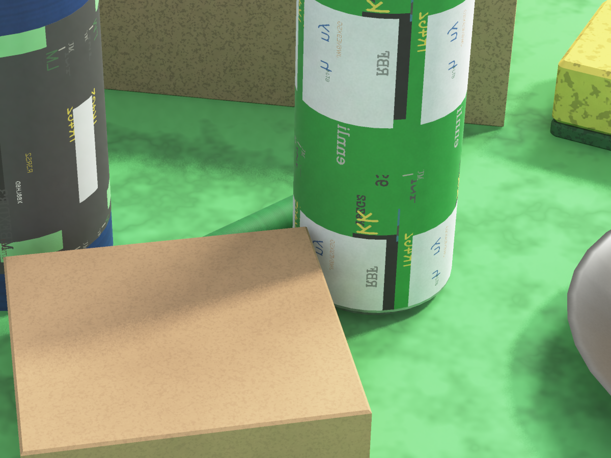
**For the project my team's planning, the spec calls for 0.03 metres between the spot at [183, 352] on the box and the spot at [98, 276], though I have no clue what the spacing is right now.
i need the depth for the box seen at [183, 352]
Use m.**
0.47 metres

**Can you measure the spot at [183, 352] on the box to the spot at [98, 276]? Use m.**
0.04 metres

